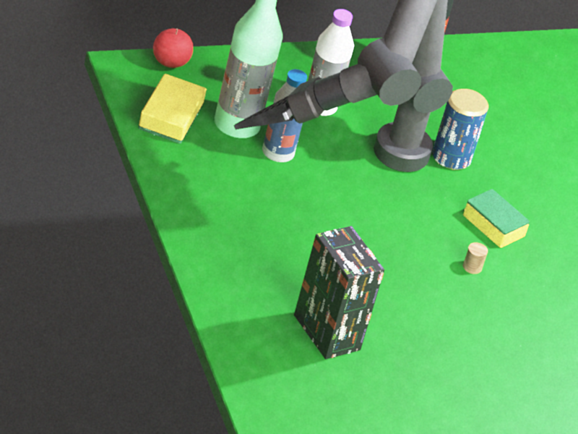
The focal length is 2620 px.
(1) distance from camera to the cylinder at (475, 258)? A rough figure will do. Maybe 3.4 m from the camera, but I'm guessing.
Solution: 4 m
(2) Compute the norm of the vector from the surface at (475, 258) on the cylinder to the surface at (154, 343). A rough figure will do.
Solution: 1.1 m
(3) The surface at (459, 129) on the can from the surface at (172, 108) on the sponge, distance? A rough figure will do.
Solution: 0.5 m
